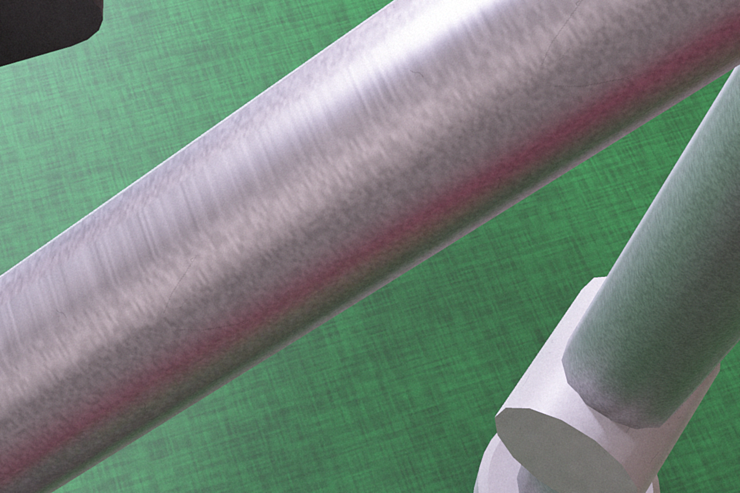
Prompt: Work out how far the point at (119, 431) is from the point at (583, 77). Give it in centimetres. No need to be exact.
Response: Measured in 3D, the distance from the point at (119, 431) to the point at (583, 77) is 13cm.

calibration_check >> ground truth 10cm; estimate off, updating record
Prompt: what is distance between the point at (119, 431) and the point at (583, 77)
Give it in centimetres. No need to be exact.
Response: From the point at (119, 431) to the point at (583, 77) it is 10cm.

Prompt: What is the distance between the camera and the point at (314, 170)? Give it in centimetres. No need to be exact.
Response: In camera coordinates, the point at (314, 170) has a depth of 23cm.

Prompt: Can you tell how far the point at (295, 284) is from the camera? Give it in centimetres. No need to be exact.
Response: The point at (295, 284) has a depth from the camera of 23cm.

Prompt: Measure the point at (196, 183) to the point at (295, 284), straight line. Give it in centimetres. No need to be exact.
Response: Measured in 3D, the distance from the point at (196, 183) to the point at (295, 284) is 2cm.

